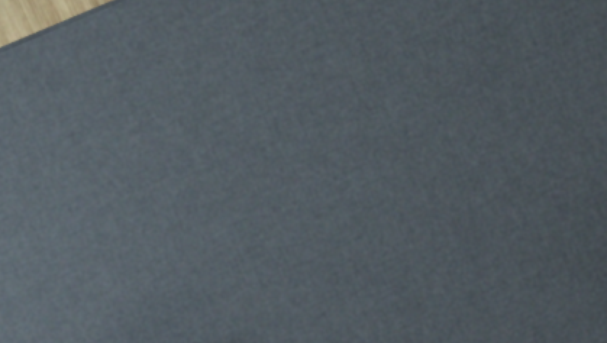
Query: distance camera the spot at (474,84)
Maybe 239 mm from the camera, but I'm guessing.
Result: Its depth is about 219 mm.
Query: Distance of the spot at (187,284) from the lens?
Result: About 208 mm.
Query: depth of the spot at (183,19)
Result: It's roughly 207 mm from the lens.
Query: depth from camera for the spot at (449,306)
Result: About 218 mm.
